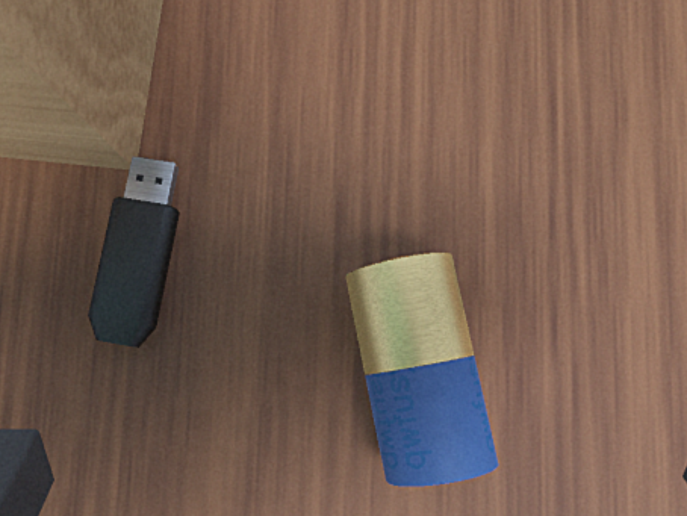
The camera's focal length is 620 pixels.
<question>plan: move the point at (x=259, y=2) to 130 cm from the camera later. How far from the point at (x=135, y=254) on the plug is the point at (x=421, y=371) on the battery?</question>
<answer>About 7.8 cm.</answer>
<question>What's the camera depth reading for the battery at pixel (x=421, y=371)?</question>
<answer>About 13.7 cm.</answer>
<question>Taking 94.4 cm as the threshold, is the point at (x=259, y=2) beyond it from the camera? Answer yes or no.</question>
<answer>No.</answer>
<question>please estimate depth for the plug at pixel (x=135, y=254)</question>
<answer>About 15.8 cm.</answer>
